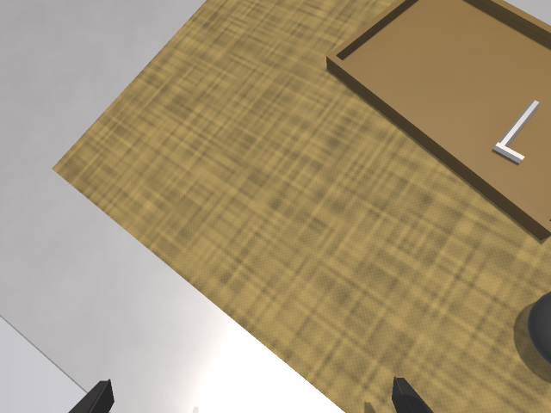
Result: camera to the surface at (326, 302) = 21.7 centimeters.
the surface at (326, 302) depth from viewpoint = 21.7 centimeters
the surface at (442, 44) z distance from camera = 26.4 centimeters
